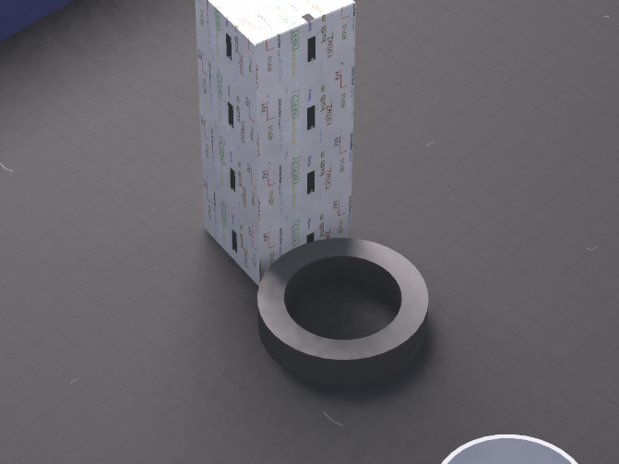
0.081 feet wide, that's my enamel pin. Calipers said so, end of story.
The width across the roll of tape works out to 0.4 feet.
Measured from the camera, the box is 4.6 feet away.
